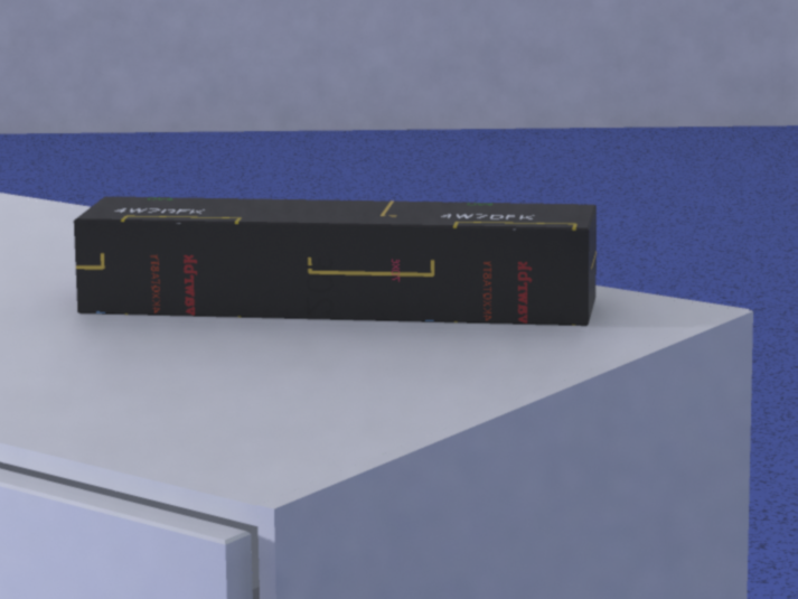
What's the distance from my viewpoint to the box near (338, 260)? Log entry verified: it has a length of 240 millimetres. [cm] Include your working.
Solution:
Actual size ≈ 24.0 cm, as given
Endpoints: (76, 256), (596, 265)
Size in pixels = √((596 - 76)² + (265 - 256)²) = 520 px
Focal length ≈ 2420 px
Distance = focal length · actual size / size in pixels = 2420 · 24.0 / 520 = 111.7 cm
